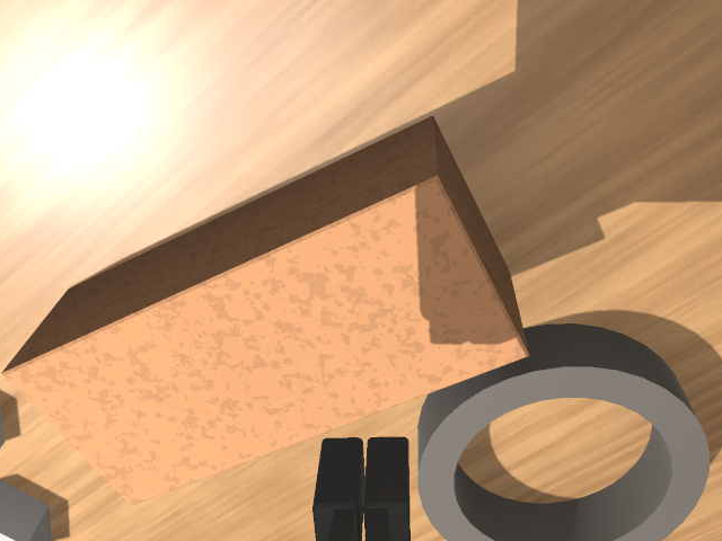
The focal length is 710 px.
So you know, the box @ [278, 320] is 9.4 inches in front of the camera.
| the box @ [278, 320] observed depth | 9.4 inches |
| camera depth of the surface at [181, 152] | 10.8 inches |
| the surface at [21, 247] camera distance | 11.8 inches |
